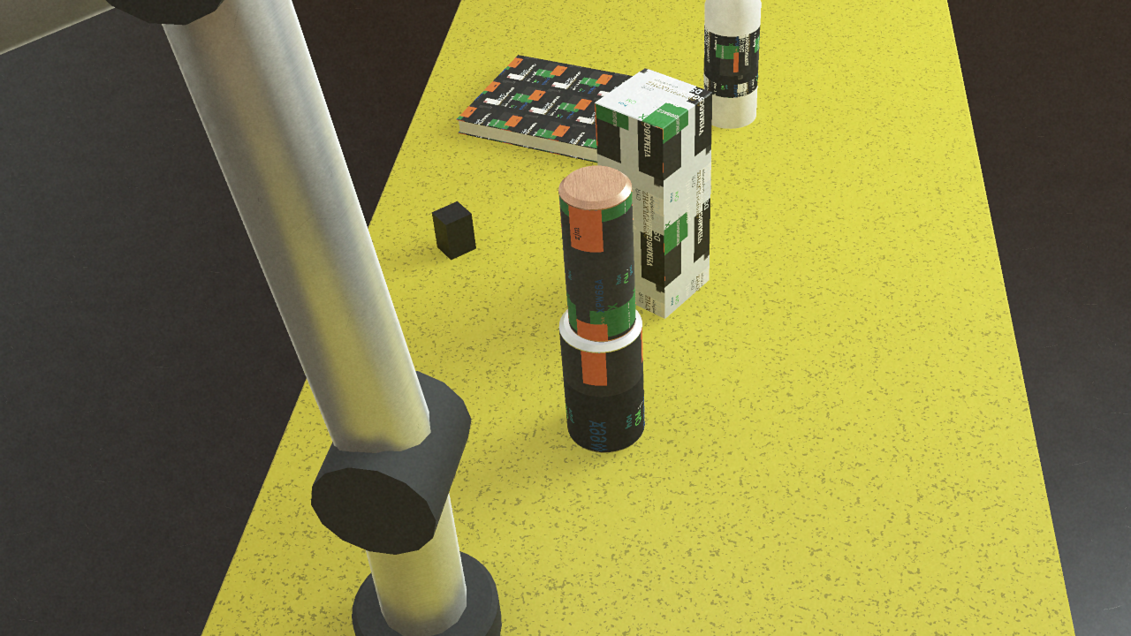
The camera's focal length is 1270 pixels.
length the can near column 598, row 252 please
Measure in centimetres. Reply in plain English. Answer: That's around 13.8 cm.
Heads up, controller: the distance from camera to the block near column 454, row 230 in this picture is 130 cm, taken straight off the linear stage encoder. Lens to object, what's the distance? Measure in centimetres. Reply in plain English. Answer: Using the given value, 130 cm.
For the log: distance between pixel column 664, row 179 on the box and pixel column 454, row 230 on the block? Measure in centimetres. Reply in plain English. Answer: Straight line: 27 cm.
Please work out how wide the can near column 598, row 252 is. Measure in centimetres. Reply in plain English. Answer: 5.3 cm
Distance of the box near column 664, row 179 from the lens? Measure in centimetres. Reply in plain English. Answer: That's 112.3 cm.
